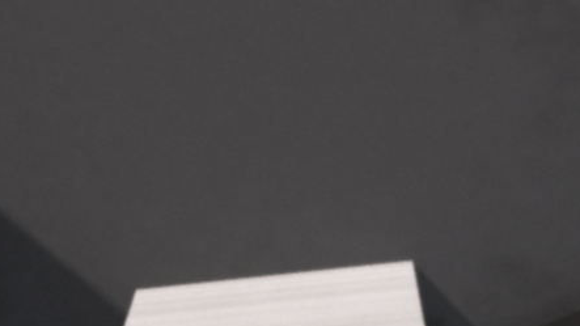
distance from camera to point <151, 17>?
about 12.1 centimetres
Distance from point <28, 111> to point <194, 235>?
about 4 centimetres
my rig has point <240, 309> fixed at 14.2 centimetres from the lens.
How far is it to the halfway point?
7.1 centimetres
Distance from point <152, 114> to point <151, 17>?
about 1.9 centimetres
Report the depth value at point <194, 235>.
about 14.4 centimetres
